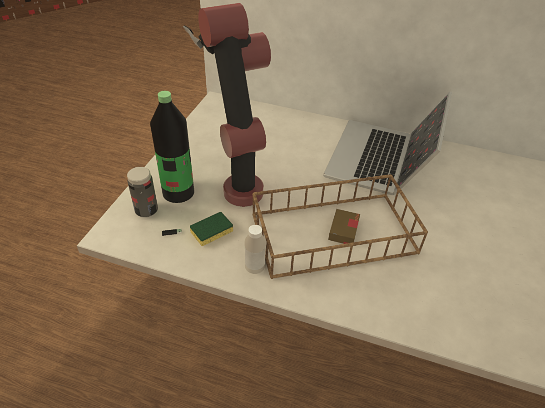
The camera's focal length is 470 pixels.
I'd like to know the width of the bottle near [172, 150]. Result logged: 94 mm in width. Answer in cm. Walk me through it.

True size = 9.4 cm, as given
So the width is 9.4 cm.
